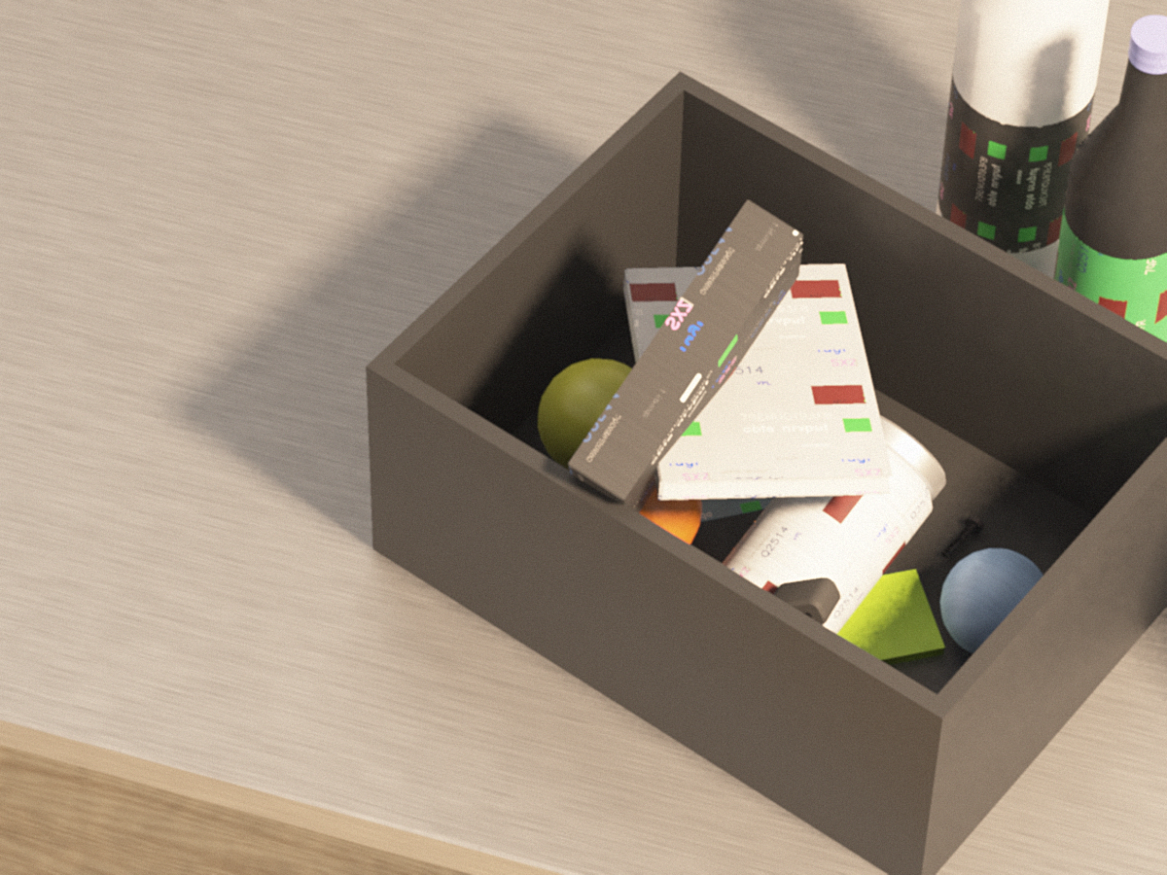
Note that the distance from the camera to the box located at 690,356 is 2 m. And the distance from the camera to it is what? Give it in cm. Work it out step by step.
Depth = 200.0 cm (from the question)
So the depth is 200.0 cm.
